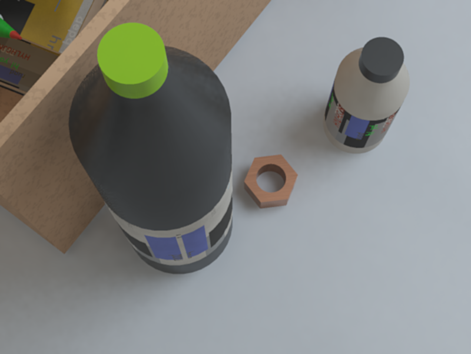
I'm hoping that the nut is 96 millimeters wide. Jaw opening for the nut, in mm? 39 millimeters.
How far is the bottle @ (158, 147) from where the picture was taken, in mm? 377 millimeters.
